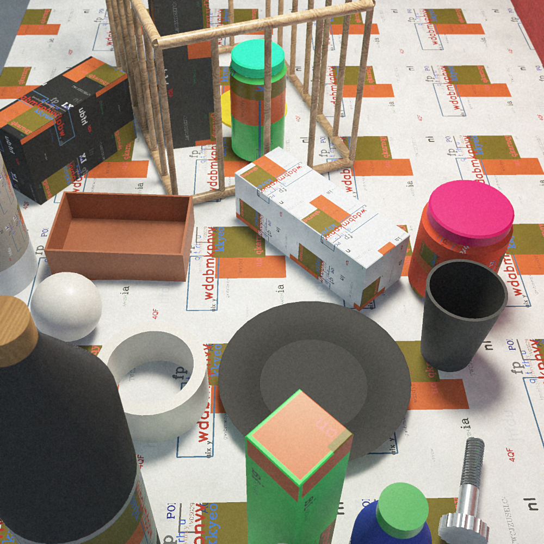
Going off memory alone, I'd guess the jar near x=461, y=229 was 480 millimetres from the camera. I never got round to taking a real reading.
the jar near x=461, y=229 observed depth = 652 millimetres.
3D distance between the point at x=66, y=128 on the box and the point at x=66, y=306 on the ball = 246 millimetres.
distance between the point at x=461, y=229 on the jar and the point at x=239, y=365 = 241 millimetres.
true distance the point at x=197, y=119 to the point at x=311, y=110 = 156 millimetres.
